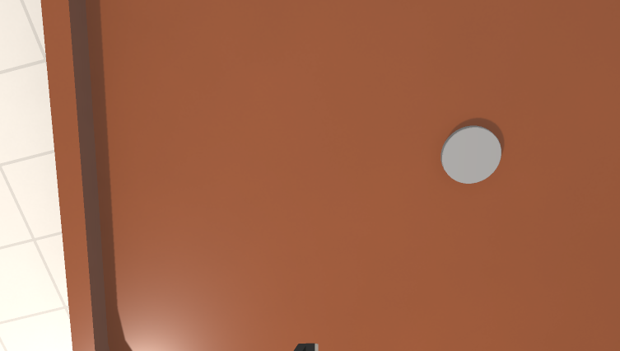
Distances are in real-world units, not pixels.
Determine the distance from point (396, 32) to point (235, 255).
0.09 m

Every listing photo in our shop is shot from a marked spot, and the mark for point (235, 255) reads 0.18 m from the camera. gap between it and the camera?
0.18 m

